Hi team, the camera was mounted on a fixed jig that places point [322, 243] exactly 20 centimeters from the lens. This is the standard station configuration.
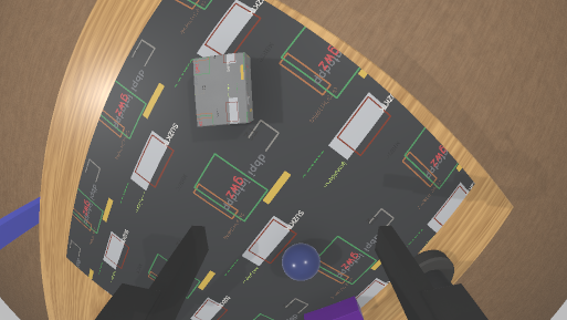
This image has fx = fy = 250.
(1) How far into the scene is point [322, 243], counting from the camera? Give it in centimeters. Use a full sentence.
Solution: Along the camera's viewing axis, point [322, 243] is 20 centimeters out.
